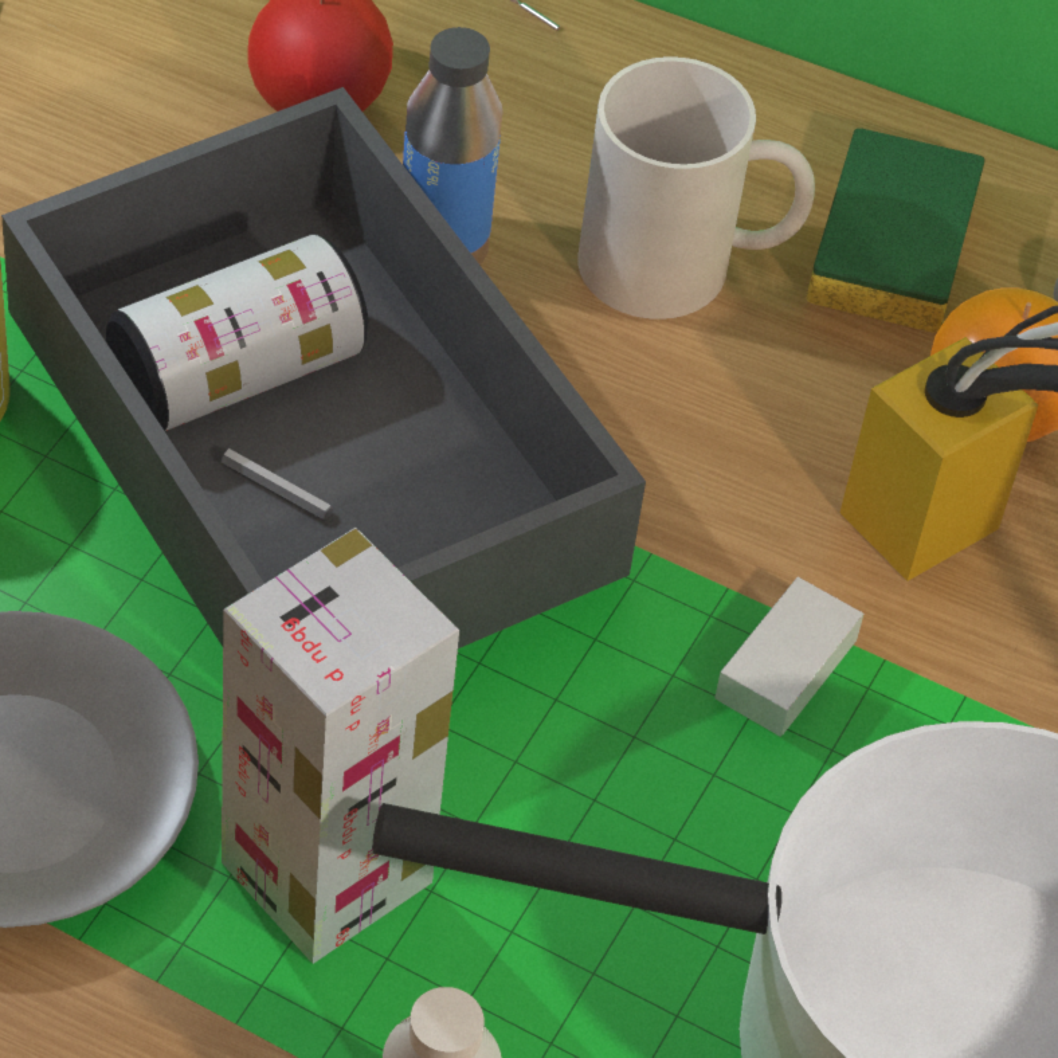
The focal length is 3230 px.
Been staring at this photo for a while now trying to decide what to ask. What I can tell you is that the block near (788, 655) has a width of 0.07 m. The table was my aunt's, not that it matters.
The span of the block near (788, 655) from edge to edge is 0.07 m.
